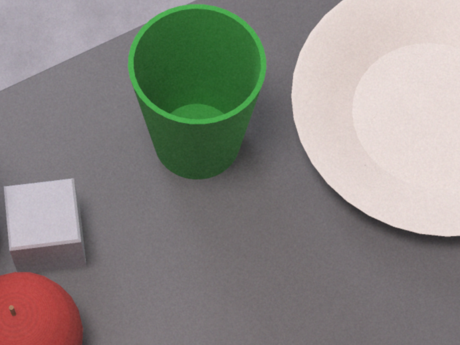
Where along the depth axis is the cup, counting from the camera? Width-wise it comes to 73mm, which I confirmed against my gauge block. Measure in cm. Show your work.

Real size ≈ 7.3 cm (from the question)
Edge pixels: (141, 110), (265, 66)
Size in pixels = √((265 − 141)² + (110 − 66)²) = 132 px
Focal length ≈ 1250 px
Distance from the camera = focal length × real size / size in pixels = 1250 × 7.3 / 132 = 69.1 cm
